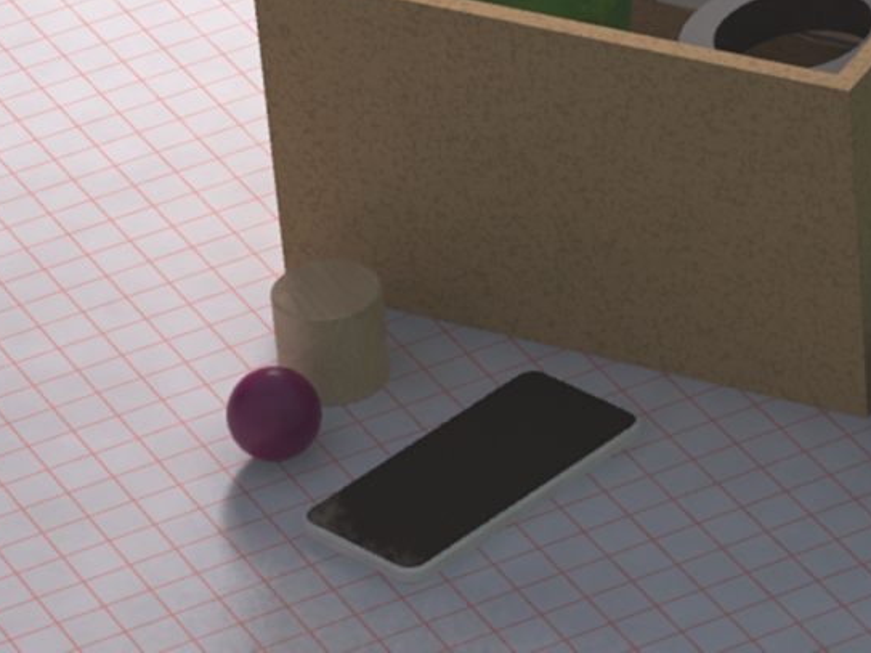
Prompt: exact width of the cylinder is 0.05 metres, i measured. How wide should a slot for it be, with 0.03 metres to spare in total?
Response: 0.08 metres.

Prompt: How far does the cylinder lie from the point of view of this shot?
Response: ~2.86 metres.

